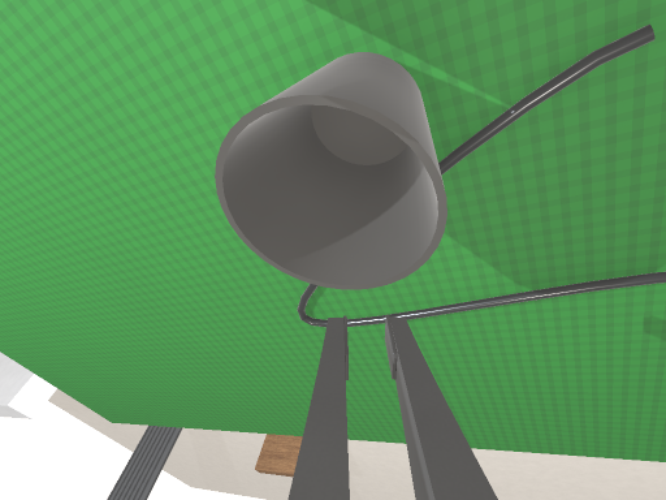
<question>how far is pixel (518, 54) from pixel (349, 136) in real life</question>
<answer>Around 8.5 centimeters</answer>
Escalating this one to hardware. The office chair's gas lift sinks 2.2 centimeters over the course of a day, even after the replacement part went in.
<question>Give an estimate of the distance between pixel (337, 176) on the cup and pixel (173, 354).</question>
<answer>Around 35.3 centimeters</answer>
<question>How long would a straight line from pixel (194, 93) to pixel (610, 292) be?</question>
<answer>Around 27.7 centimeters</answer>
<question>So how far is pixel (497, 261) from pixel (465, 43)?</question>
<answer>Around 13.3 centimeters</answer>
